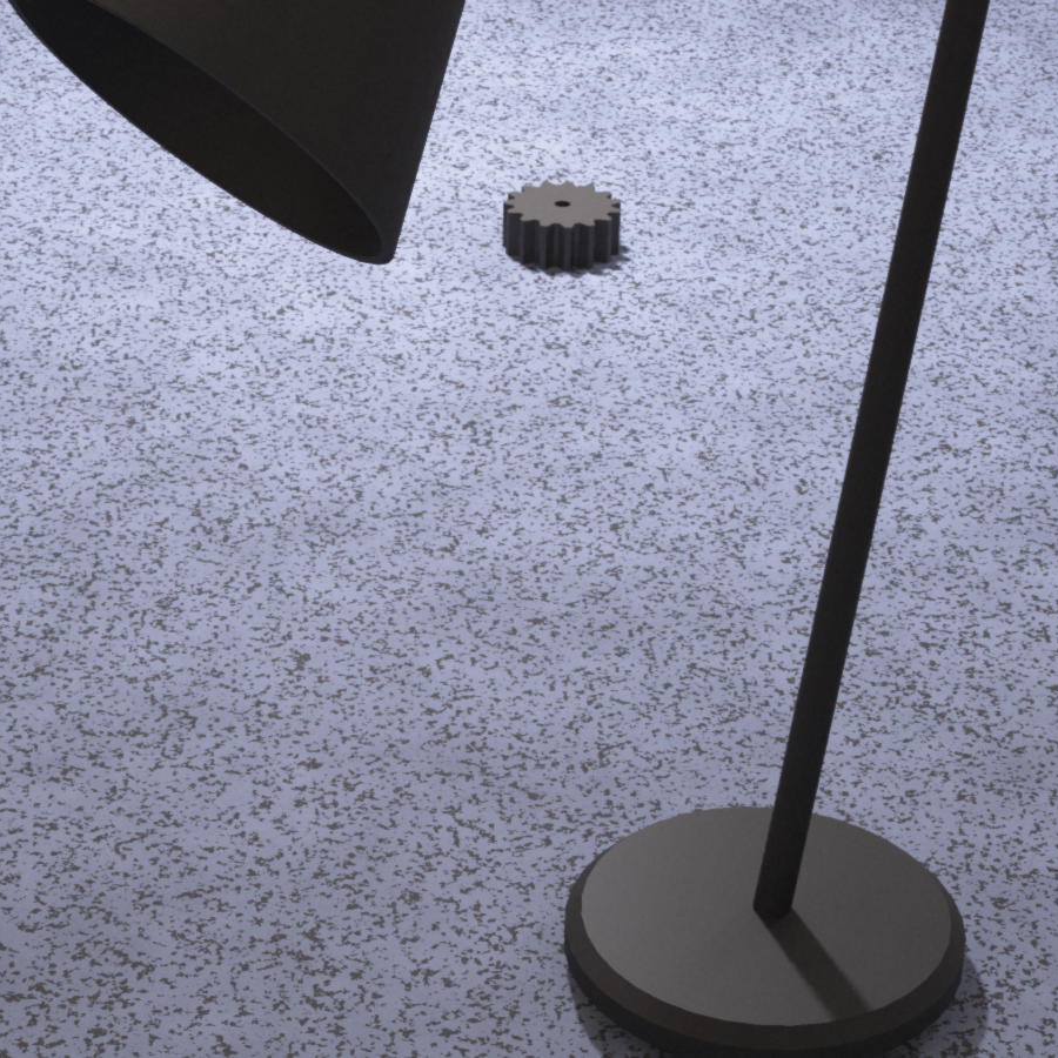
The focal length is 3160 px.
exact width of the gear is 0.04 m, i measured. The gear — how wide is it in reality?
0.04 m
